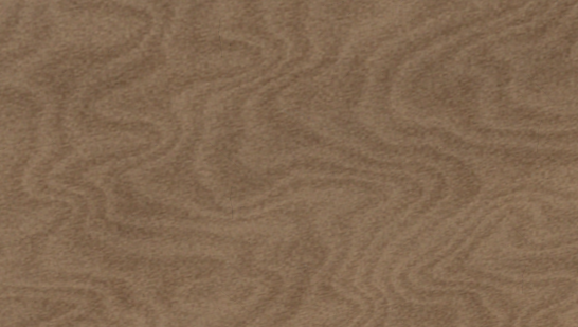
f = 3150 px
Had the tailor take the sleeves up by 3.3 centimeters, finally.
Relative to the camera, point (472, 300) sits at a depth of 65.8 centimeters.
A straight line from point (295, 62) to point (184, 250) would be 6.6 centimeters long.
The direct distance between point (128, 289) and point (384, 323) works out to 6.6 centimeters.
